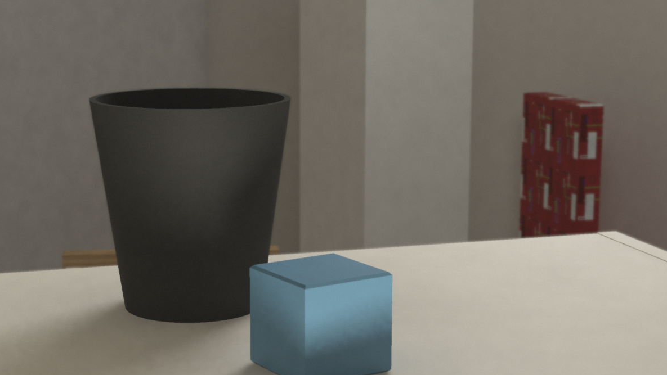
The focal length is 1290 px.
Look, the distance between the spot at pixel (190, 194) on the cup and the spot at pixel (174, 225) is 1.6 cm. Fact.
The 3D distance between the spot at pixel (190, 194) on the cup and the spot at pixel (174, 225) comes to 1.6 cm.
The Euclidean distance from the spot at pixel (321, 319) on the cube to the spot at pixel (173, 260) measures 10.7 cm.
